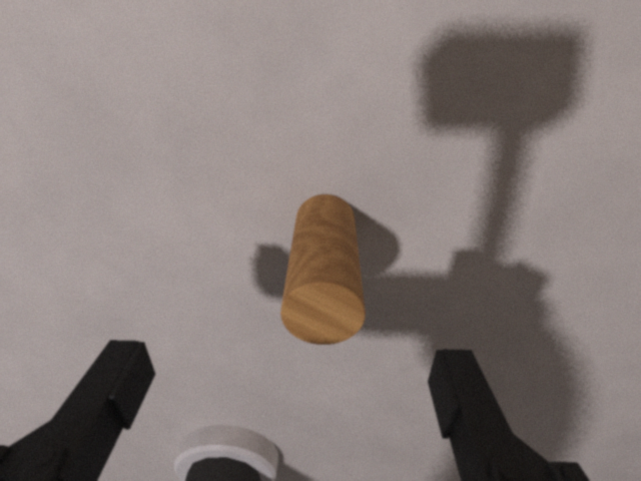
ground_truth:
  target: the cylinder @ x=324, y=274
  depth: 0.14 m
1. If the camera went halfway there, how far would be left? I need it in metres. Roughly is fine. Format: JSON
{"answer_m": 0.07}
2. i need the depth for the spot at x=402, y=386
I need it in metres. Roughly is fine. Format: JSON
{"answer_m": 0.29}
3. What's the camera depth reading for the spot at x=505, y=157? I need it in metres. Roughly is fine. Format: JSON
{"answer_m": 0.19}
